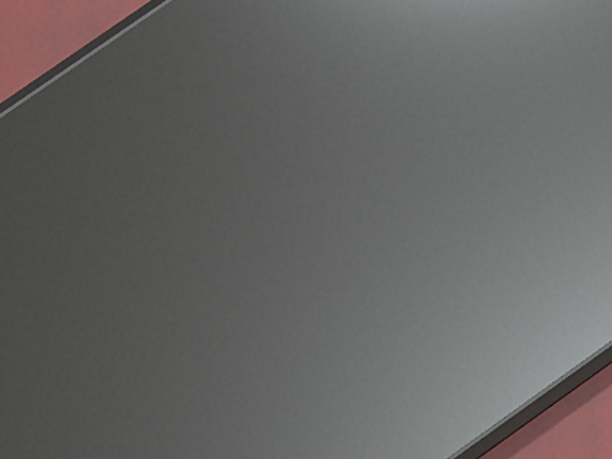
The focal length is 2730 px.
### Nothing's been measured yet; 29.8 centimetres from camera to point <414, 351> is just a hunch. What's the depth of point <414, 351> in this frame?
33.8 centimetres.

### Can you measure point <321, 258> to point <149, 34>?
It comes to 3.6 centimetres.

